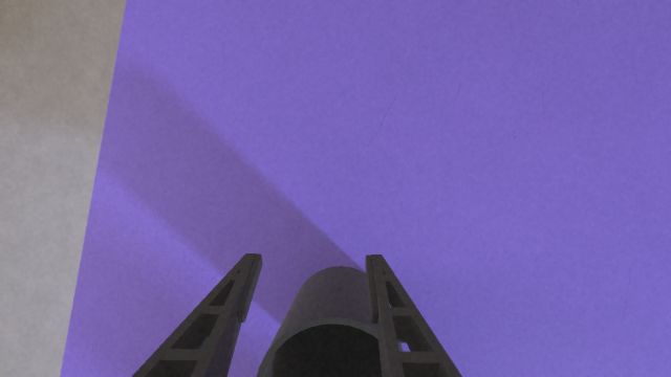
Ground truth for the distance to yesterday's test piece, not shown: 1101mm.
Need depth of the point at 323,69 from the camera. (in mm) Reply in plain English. The camera is 259mm from the point at 323,69.
